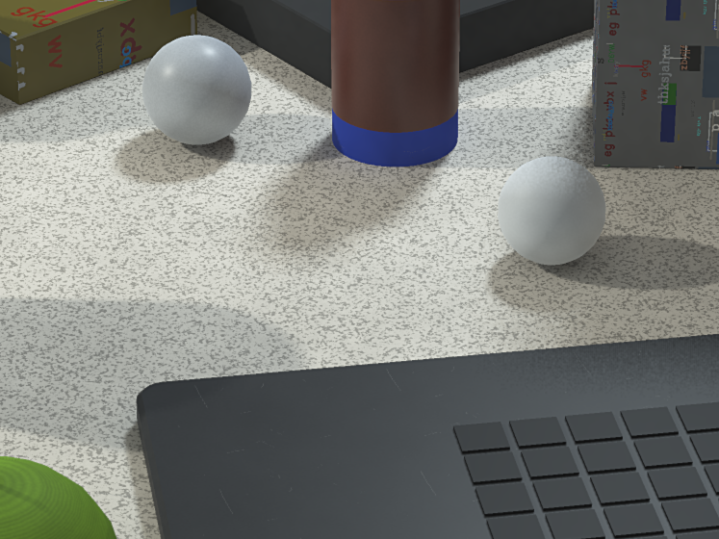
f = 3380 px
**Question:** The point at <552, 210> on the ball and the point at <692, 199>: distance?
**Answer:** They're about 9.1 centimeters apart.

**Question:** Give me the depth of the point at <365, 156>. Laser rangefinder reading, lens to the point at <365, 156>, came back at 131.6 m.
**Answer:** That 131.6 m doesn't fit this picture. I'd estimate 131.6 centimeters.

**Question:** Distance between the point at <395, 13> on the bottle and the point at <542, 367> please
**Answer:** Around 18.7 centimeters, point to point.

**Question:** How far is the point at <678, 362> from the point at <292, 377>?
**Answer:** Looks like 13.3 centimeters.

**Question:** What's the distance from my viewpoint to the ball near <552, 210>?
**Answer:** I'd estimate 122.1 centimeters.

